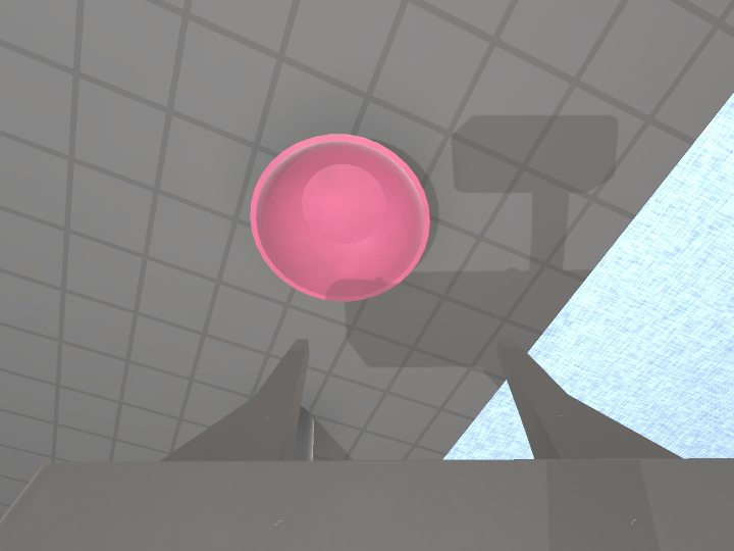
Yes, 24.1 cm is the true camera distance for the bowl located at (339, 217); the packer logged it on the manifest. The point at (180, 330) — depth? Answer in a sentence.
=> Relative to the camera, the point at (180, 330) sits at a depth of 28.8 cm.
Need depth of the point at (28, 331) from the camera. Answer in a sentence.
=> The point at (28, 331) sits 29 cm from the camera.
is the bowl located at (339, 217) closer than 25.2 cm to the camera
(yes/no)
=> Yes.
